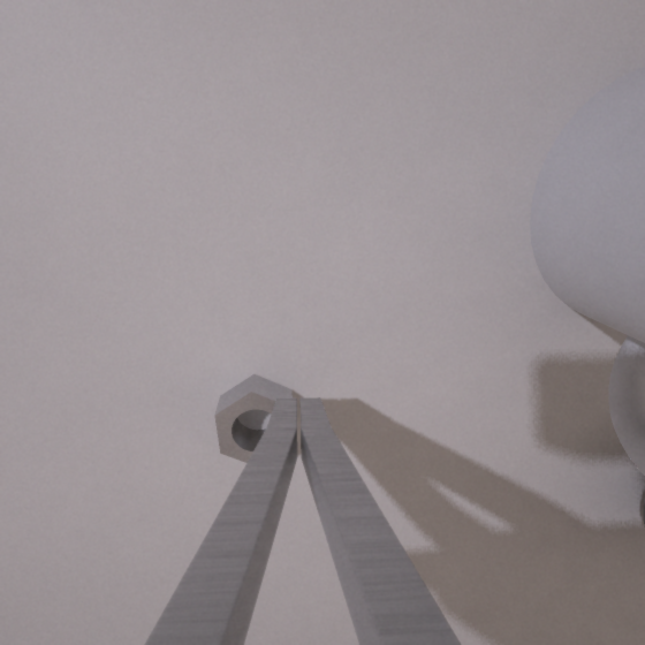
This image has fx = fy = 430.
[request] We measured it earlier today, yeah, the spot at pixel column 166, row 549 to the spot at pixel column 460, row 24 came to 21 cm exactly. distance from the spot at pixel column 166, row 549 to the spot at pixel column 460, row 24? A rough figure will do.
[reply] 21 cm
